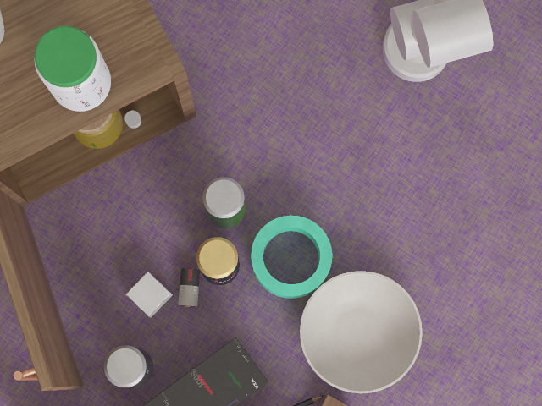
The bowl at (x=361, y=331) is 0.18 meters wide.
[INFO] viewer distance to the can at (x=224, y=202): 2.08 meters
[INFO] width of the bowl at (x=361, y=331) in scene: 0.18 meters
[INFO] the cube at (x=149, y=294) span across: 0.05 meters
